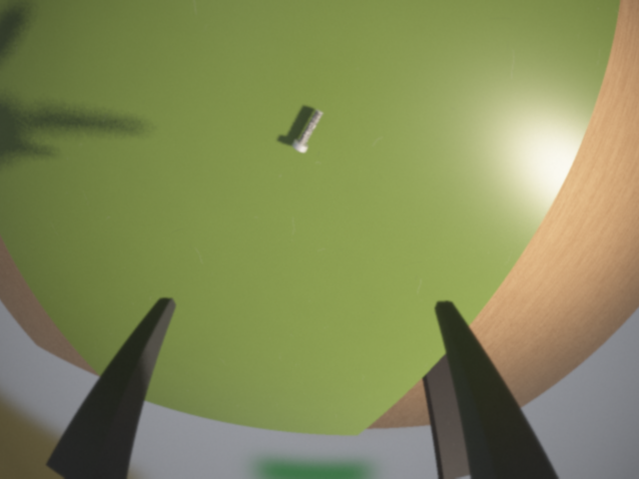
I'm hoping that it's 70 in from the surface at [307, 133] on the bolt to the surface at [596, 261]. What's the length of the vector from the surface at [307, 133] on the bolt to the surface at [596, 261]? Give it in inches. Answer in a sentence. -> Going straight from the surface at [307, 133] on the bolt to the surface at [596, 261] covers 95.1 in.
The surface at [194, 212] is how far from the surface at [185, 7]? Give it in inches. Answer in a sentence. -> As the crow flies, the surface at [185, 7] to the surface at [194, 212] is 5.9 in.
